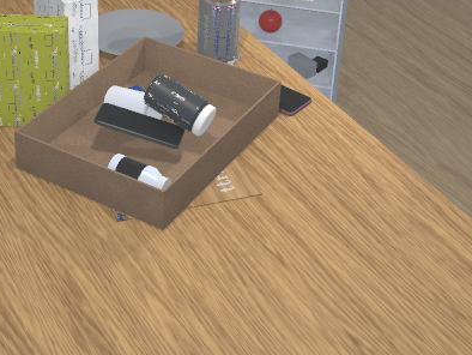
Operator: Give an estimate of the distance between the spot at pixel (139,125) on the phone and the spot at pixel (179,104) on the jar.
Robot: Approximately 0.08 m
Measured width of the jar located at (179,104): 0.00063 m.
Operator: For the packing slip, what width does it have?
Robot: It looks closer to 0.06 m, so I'd double-check that 0.00063 m.
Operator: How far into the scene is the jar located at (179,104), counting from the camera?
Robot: Approximately 1.81 m
